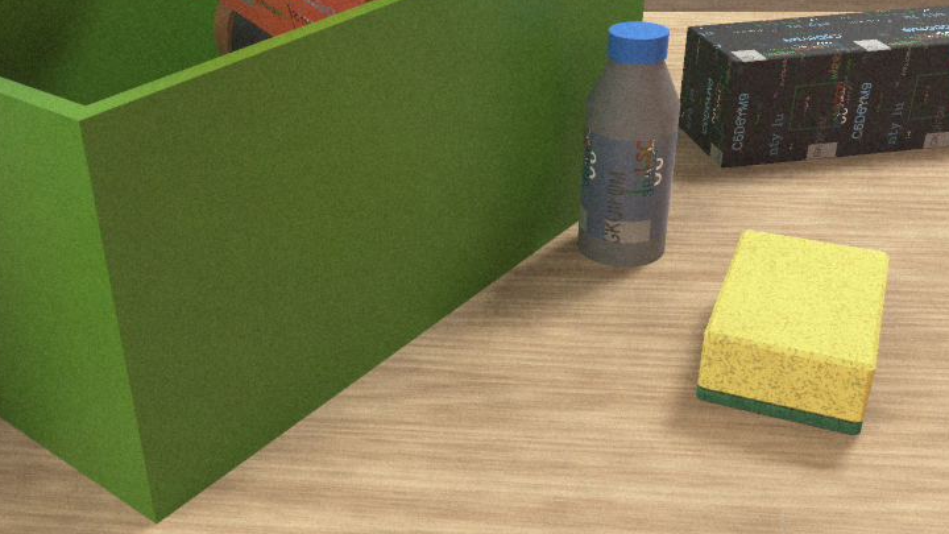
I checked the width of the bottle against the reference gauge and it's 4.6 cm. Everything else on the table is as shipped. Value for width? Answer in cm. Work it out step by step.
True size = 4.6 cm, as given
No estimate is needed, so the answer is 4.6 cm.
